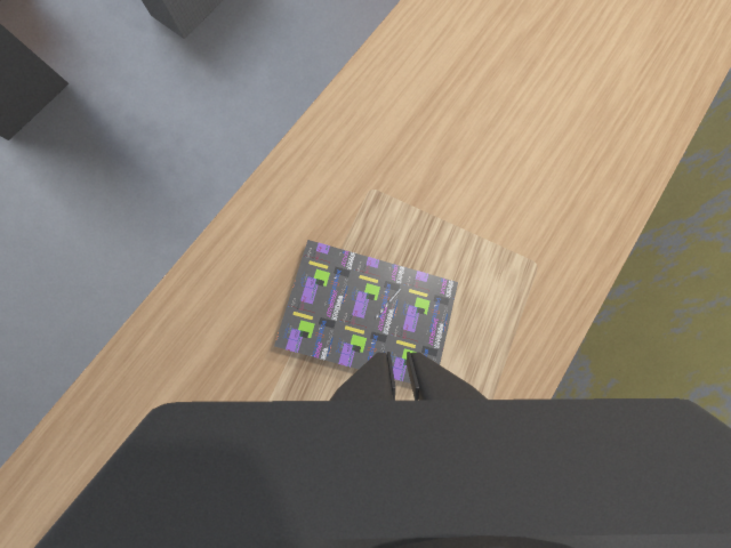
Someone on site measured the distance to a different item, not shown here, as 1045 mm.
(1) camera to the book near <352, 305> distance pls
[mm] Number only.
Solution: 414
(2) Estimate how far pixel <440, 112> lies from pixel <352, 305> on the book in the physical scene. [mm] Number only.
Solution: 345
